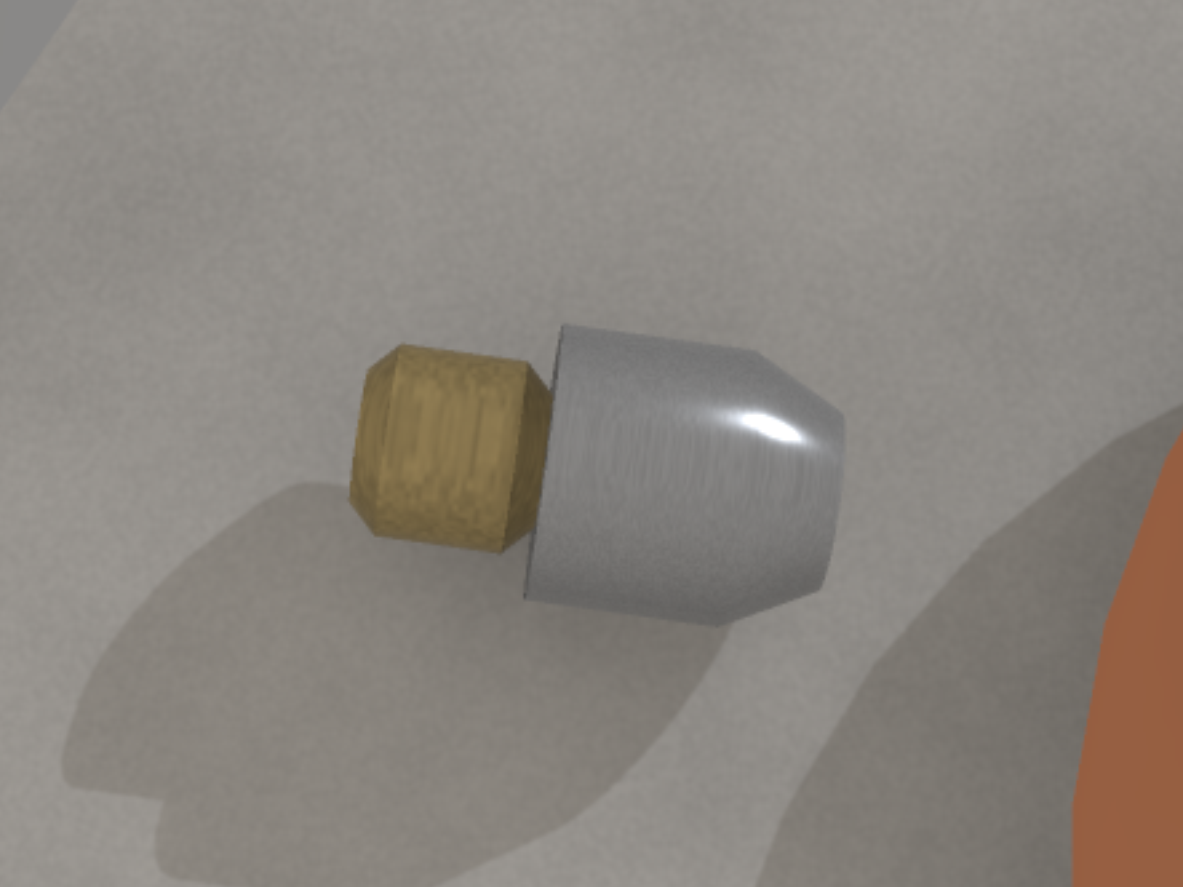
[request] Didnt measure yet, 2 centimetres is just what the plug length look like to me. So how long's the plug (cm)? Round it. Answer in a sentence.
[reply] I make the plug about 4 centimetres.
